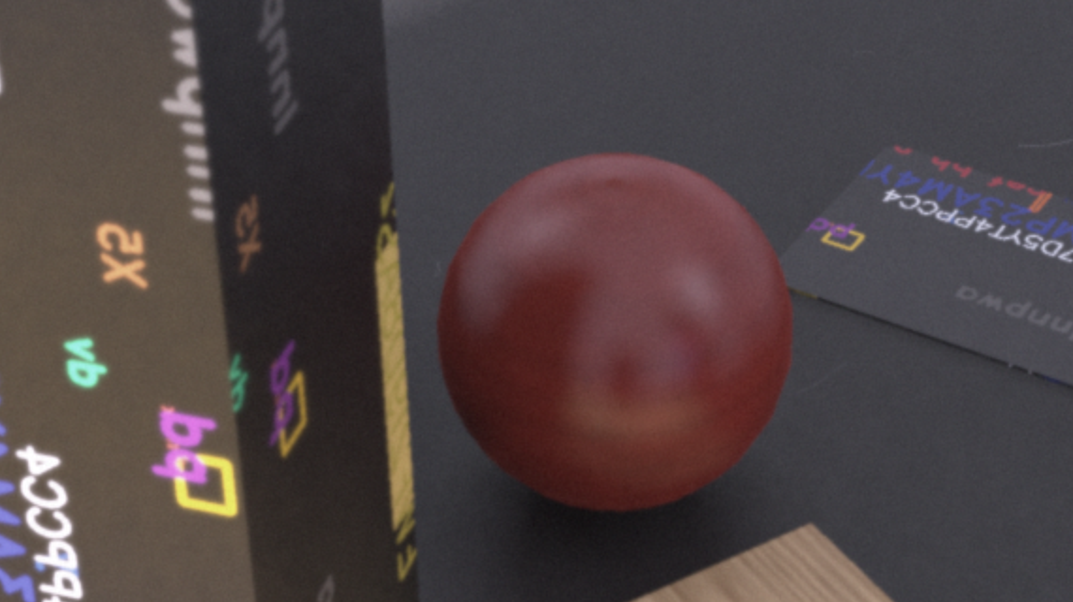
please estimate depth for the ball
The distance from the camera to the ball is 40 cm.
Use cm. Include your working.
Depth = 40.0 cm (your figure)
So the depth is 40.0 cm.
